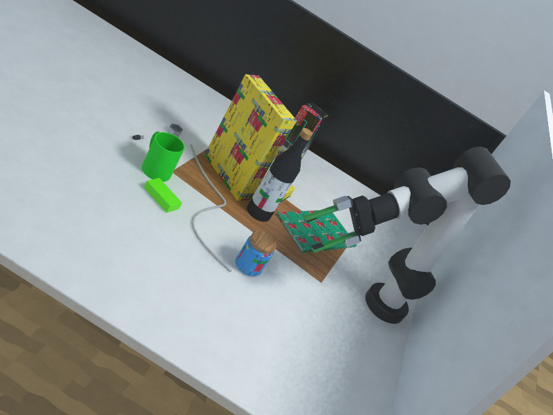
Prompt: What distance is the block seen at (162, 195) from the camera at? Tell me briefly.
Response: Looks like 1.71 metres.

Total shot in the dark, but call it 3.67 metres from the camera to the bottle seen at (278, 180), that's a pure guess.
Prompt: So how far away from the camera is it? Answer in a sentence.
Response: It's roughly 1.79 metres from the lens.

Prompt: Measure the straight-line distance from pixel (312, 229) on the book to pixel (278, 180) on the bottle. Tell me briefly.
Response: Somewhere around 0.23 metres.

